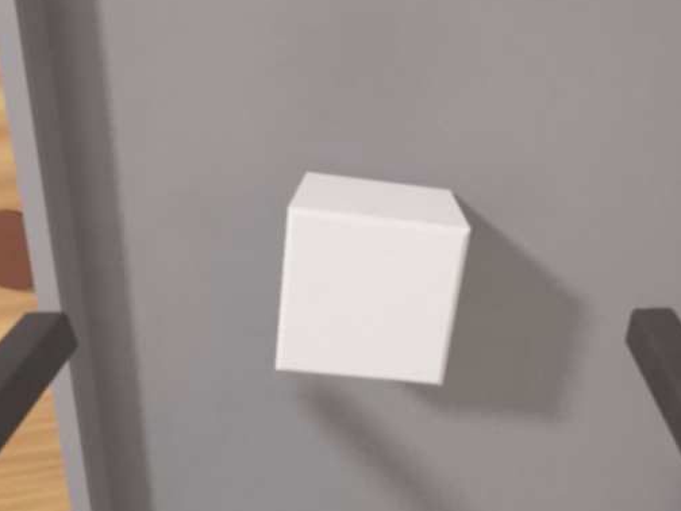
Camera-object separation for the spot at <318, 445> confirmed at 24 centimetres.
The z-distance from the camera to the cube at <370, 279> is 16 centimetres.
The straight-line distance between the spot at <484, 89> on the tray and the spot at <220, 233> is 10 centimetres.
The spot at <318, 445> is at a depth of 24 centimetres.
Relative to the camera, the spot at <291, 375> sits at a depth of 23 centimetres.
